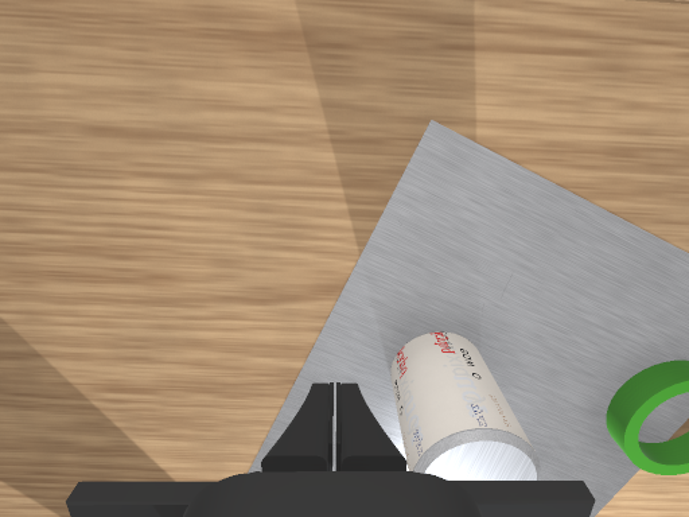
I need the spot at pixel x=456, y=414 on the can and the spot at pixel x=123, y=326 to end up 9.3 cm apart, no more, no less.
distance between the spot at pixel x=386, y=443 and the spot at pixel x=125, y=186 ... 25.7 cm.
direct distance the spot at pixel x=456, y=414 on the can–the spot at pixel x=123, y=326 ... 25.2 cm.
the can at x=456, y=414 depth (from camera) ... 23.5 cm.
